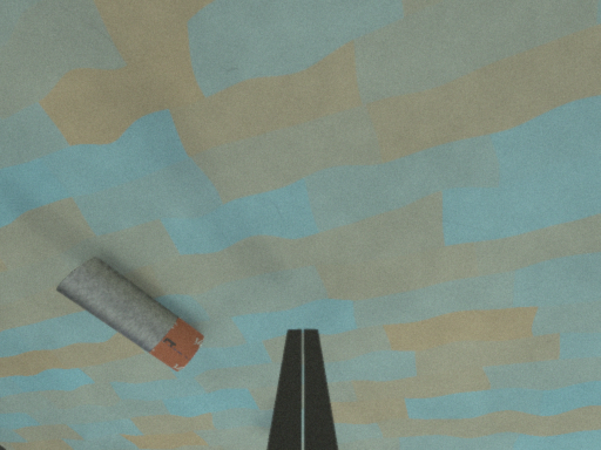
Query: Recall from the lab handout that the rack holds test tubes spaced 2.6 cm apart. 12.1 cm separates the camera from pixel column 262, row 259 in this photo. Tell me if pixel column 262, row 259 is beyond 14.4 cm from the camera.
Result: nope
